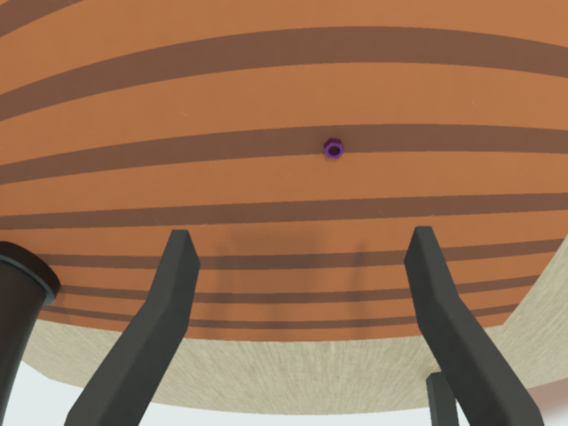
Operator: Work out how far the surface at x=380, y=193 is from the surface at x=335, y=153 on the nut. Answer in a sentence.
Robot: It's about 0.042 m.
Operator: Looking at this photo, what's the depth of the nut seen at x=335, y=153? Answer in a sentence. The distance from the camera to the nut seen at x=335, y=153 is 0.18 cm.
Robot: I think there's been a mix-up: it looks like 0.182 m, not 0.18 cm.
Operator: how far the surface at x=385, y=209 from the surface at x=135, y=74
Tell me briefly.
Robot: Roughly 0.166 m.
